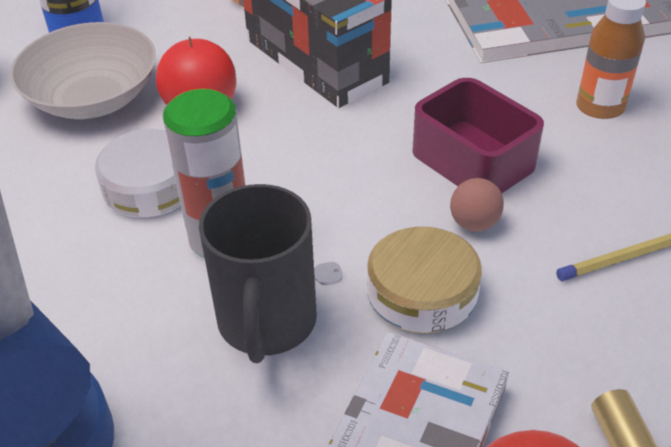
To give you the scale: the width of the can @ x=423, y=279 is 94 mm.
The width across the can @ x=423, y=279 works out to 94 mm.
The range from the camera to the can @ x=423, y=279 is 725 mm.
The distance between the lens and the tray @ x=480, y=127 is 903 mm.
